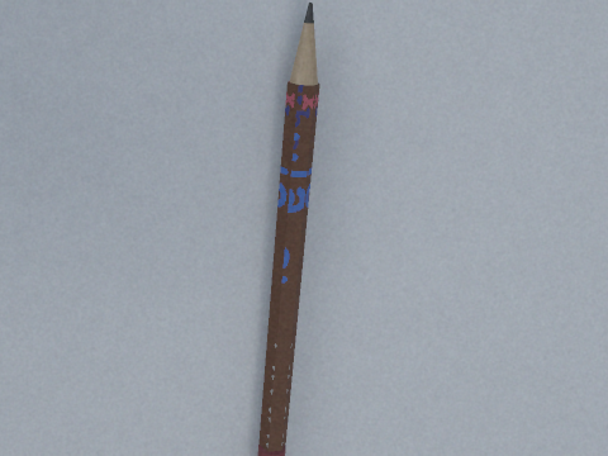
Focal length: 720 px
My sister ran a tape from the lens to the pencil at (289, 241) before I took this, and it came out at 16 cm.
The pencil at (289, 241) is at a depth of 16 cm.
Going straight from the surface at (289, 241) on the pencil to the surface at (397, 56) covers 4.7 cm.
